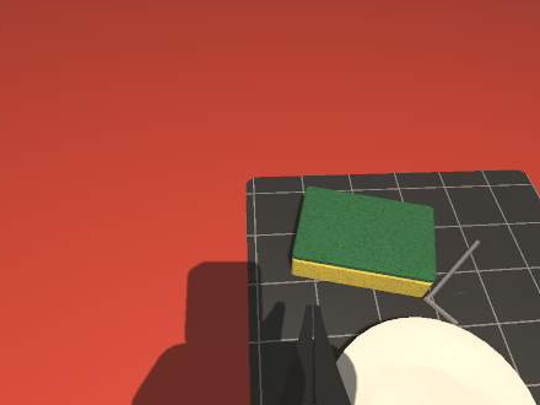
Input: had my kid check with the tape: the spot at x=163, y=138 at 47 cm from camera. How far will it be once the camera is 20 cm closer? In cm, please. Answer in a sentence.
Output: It works out to 27 cm.
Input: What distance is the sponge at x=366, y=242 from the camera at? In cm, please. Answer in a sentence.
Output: The depth is 33.3 cm.
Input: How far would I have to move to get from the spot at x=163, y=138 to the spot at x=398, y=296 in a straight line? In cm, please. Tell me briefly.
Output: 31.6 cm
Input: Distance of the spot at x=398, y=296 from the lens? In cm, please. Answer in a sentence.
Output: That's 34.1 cm.
